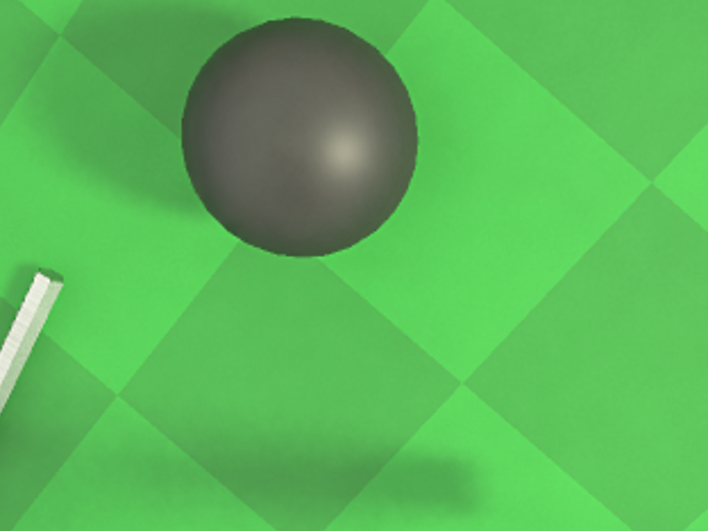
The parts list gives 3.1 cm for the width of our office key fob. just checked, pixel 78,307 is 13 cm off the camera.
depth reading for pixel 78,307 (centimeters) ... 13
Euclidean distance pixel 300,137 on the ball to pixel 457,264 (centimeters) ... 4
